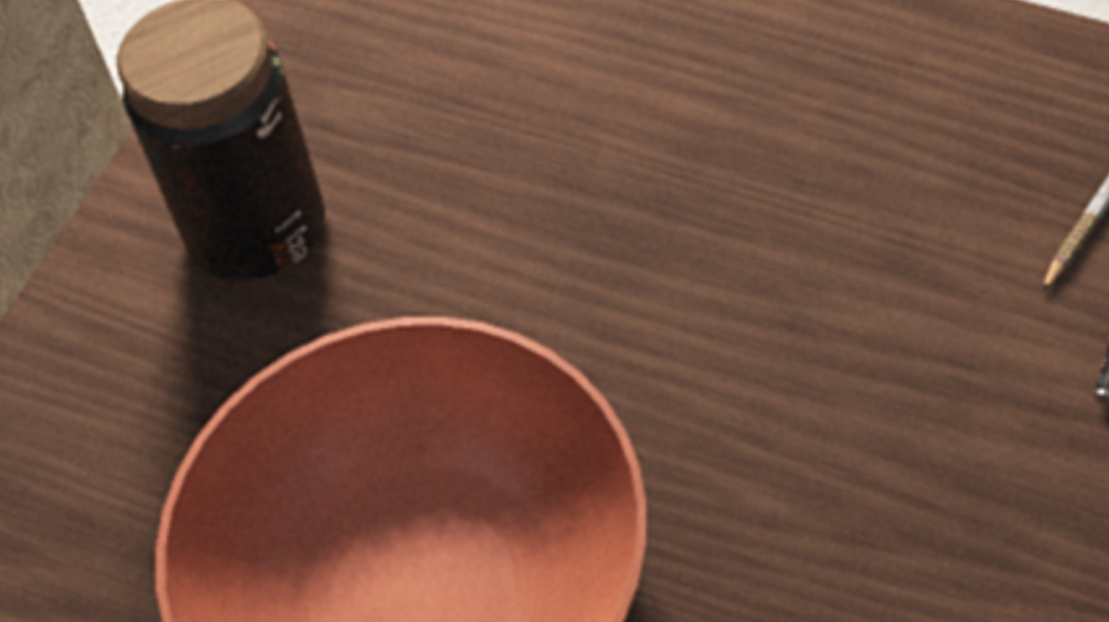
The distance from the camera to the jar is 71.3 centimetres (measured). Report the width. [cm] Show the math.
Distance ≈ 71.3 cm, as given
Endpoints: (152, 167), (294, 107)
Span in pixels = √((294 − 152)² + (167 − 107)²) = 154 px
Focal length ≈ 1820 px
Actual span = distance × span in pixels / focal length = 71.3 × 154 / 1820 = 6.0 cm
